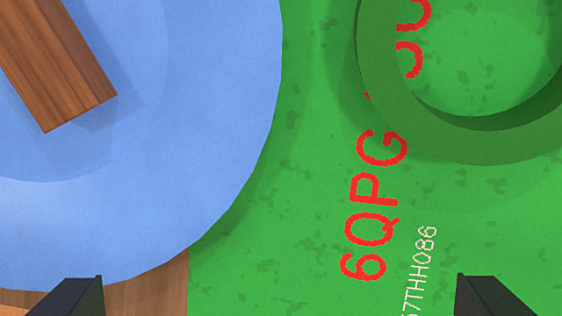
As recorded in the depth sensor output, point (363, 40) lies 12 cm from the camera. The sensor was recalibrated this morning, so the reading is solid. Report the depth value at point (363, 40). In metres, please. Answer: 0.12 metres
